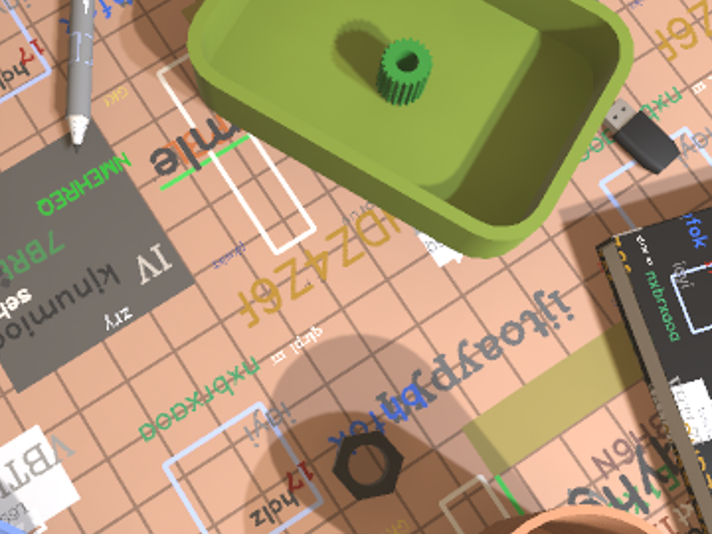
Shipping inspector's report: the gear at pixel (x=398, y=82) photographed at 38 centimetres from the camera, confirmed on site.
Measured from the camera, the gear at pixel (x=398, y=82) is 38 centimetres away.
